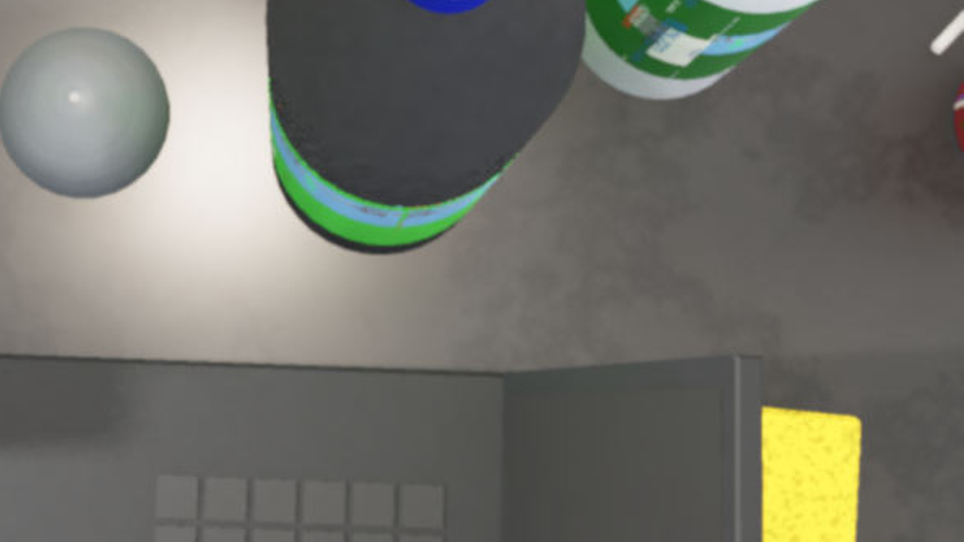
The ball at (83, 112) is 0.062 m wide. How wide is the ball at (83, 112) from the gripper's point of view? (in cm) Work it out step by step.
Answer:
Real size ≈ 6.2 cm, as given
So the width is 6.2 cm.
